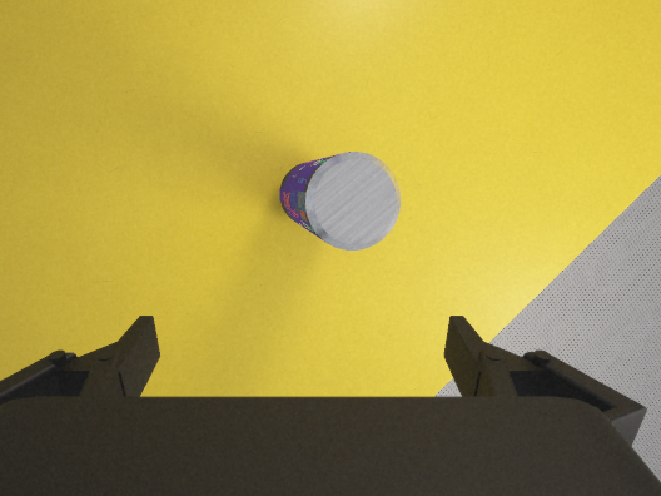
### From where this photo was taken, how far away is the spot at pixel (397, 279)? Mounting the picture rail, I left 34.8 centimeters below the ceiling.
37.8 centimeters.

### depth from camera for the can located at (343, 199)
21.7 centimeters.

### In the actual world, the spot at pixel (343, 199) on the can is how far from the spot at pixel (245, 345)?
19.3 centimeters.

